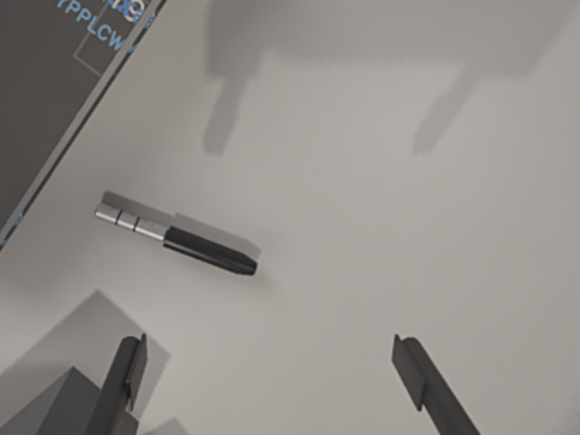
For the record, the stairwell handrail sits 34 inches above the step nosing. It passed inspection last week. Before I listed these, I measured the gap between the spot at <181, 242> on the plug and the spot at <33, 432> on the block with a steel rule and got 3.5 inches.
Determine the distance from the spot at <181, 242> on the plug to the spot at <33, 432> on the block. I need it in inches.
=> 3.5 inches
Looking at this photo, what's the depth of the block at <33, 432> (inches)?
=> 6.2 inches
